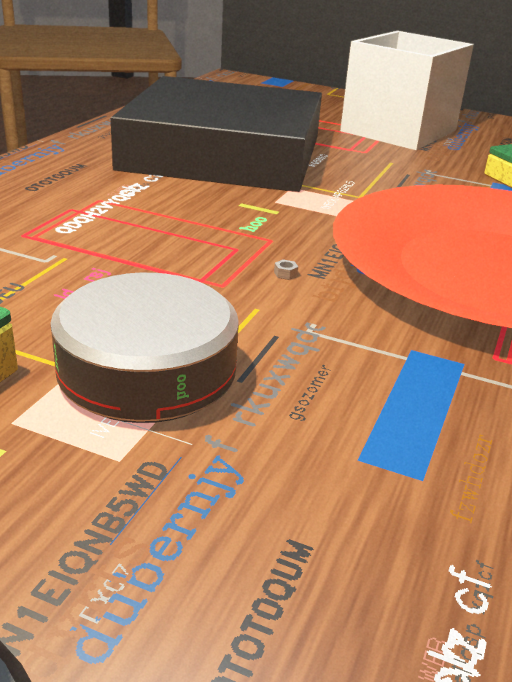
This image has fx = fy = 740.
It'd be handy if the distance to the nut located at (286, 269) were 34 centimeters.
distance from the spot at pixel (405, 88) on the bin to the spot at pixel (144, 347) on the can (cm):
47
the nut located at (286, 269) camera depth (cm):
45
